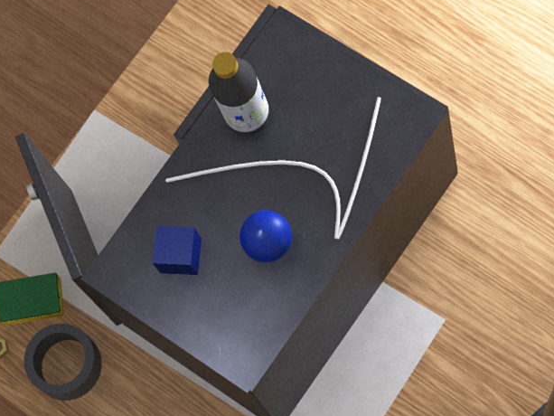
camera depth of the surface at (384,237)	2.42 m.
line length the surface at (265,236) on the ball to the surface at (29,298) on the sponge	0.49 m.
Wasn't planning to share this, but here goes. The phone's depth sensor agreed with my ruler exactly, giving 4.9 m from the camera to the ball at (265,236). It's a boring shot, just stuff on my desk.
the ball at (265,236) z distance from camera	4.9 m.
